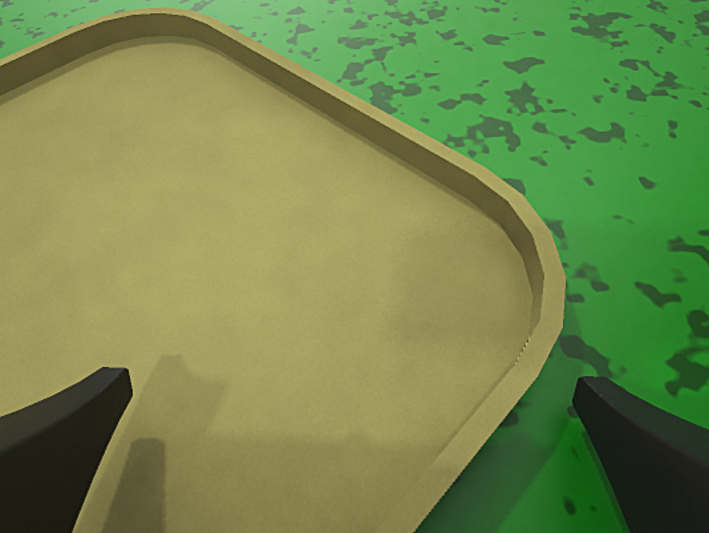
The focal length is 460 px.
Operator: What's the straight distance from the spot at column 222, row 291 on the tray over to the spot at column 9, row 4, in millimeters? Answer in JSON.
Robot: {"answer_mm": 232}
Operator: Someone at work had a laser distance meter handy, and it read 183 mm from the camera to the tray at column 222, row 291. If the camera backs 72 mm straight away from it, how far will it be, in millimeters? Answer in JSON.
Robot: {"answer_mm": 255}
